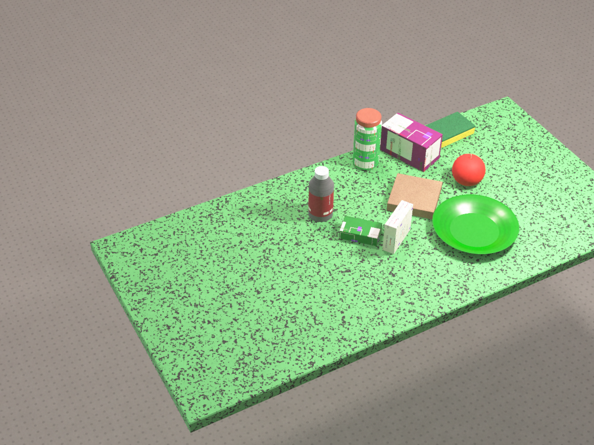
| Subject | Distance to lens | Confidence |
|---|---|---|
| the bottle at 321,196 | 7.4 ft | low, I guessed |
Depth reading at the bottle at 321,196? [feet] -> ~6.9 ft
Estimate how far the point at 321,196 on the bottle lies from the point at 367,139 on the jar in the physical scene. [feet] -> ~0.7 ft
